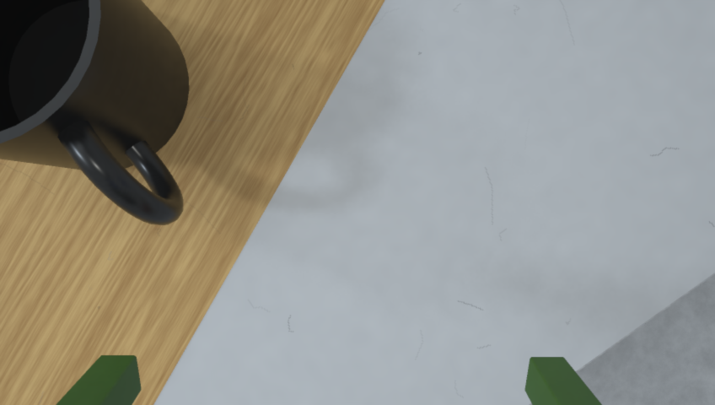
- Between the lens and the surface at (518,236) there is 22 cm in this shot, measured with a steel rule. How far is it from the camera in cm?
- 22 cm.
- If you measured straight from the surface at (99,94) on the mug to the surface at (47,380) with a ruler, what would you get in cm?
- 14 cm.
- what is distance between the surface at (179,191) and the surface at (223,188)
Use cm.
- 3 cm.
